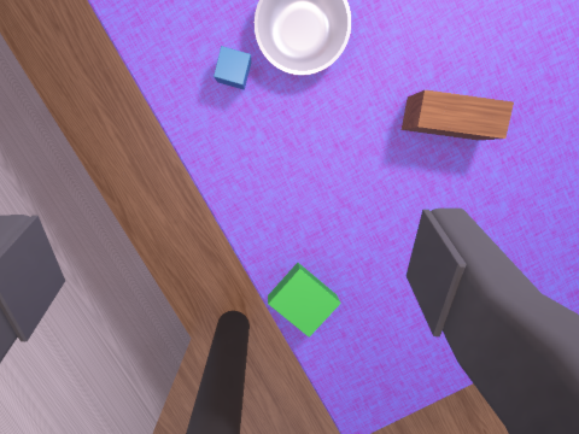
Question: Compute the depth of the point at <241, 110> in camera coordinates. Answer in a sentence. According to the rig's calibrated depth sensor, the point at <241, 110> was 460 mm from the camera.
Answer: The camera is separated from the point at <241, 110> by 460 mm.

